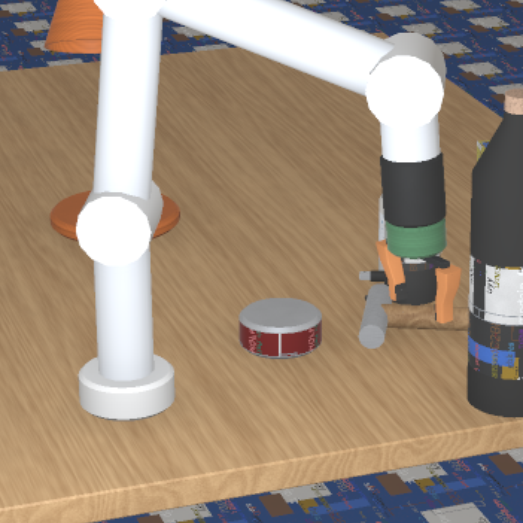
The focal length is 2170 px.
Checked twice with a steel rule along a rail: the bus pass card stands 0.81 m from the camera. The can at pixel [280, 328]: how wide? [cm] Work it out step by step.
Depth ~ 219.7 cm
Edge pixels: (239, 328), (321, 328)
Span in pixels = 321 - 239 = 82 px
Real span = depth * span in pixels / focal length = 219.7 * 82 / 2170 = 8.3 cm
